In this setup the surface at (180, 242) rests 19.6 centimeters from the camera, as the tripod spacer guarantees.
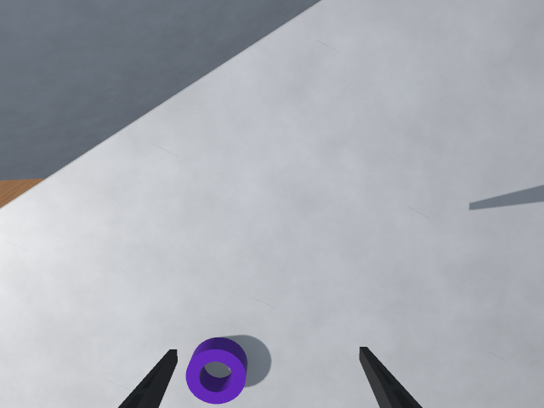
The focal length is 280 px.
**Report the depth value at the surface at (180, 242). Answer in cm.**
19.6

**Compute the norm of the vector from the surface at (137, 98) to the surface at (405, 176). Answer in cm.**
57.4

